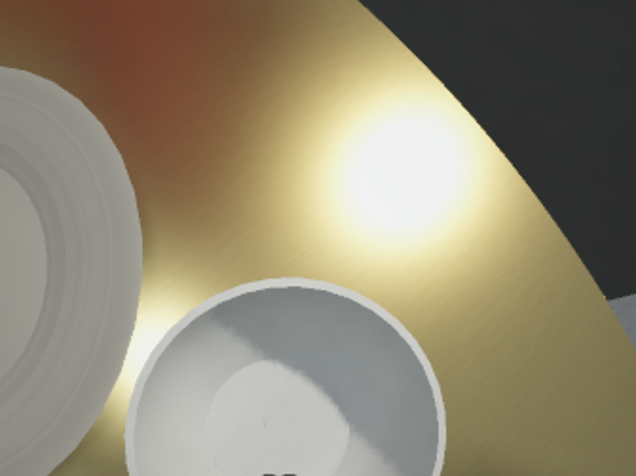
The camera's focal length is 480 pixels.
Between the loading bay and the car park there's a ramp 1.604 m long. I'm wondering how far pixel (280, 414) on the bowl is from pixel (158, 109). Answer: 0.148 m
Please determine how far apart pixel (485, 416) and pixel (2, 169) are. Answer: 0.252 m
